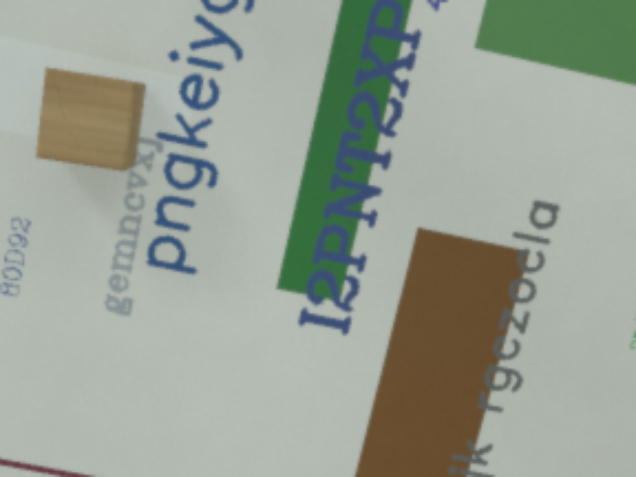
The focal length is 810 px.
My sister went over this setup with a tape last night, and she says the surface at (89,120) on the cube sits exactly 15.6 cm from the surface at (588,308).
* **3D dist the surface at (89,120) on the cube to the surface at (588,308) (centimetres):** 15.6
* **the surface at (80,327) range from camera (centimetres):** 23.5
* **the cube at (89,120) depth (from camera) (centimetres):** 20.3
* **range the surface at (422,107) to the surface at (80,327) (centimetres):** 11.9
